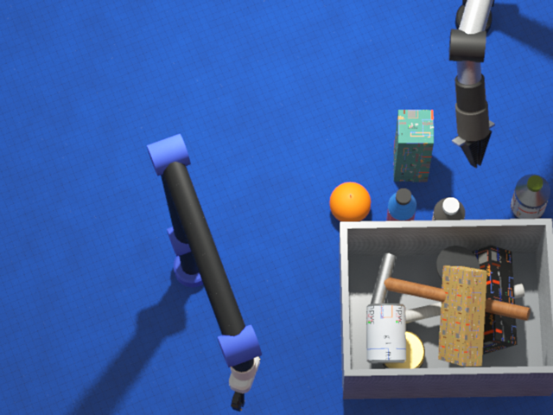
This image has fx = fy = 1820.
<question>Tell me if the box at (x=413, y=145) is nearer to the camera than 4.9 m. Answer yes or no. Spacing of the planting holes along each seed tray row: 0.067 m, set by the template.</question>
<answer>Yes.</answer>
